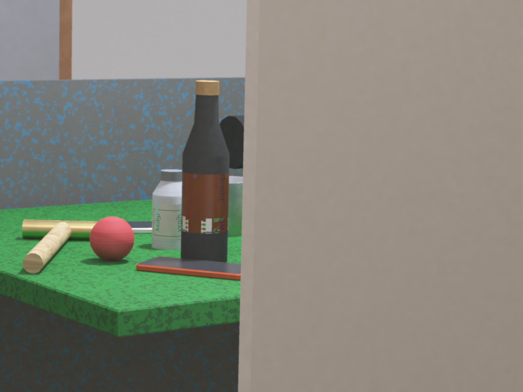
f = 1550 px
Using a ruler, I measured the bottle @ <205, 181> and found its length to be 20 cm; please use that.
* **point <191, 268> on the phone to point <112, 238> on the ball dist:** 11 cm.
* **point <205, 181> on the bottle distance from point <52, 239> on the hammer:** 19 cm.
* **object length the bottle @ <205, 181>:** 20 cm.
